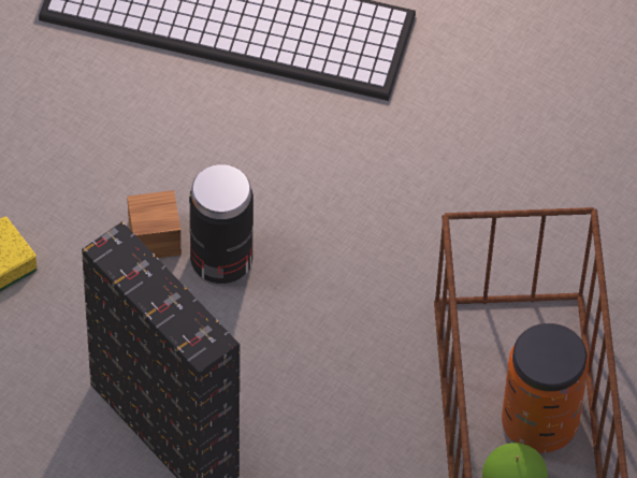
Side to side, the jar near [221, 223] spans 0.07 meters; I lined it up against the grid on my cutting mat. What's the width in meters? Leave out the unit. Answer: 0.07
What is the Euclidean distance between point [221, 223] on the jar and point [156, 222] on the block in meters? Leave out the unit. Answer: 0.12
